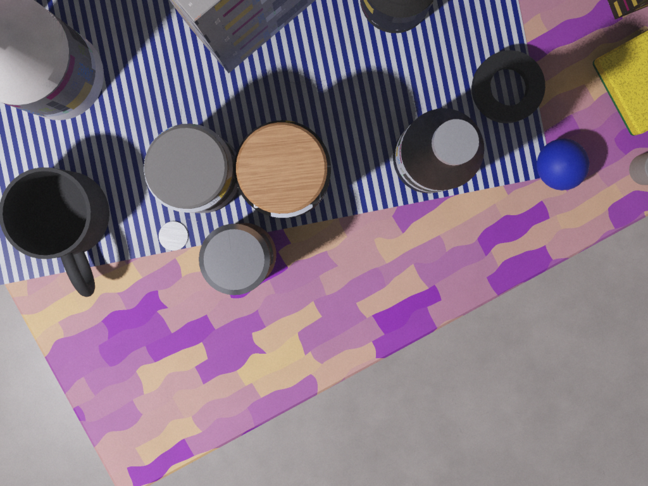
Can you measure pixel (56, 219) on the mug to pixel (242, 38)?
0.234 meters

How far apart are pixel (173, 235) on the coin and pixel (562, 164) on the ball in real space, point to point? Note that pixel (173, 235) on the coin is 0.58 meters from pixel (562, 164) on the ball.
0.58 meters

